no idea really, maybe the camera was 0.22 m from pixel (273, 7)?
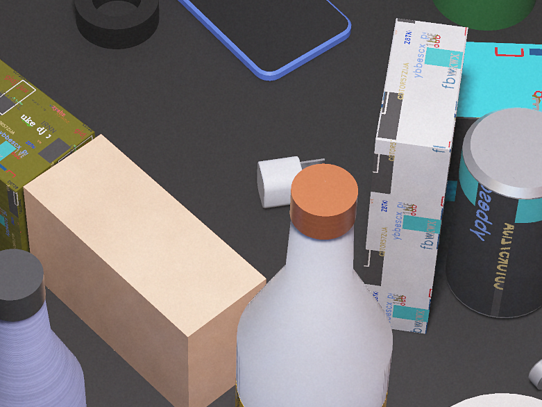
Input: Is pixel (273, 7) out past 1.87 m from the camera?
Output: No
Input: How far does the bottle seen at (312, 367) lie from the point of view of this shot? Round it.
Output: Approx. 1.05 m
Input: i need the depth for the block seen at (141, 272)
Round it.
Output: Approx. 1.23 m
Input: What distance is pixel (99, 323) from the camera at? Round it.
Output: Approx. 1.29 m
